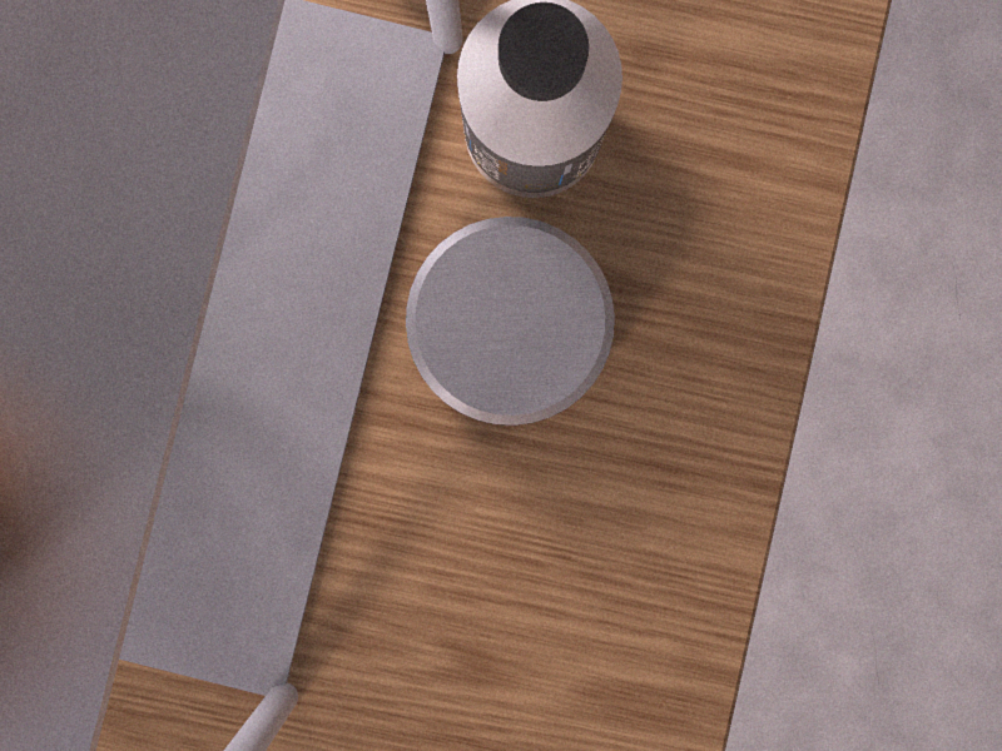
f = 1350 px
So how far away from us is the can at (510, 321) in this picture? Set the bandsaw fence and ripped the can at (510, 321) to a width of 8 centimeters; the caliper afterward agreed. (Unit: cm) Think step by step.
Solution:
Physical span ≈ 8.0 cm (from the question)
Edge pixels: (436, 393), (582, 247)
Span in pixels = √((582 - 436)² + (393 - 247)²) = 206 px
Depth = focal length × physical span / span in pixels = 1350 × 8.0 / 206 = 52.4 cm
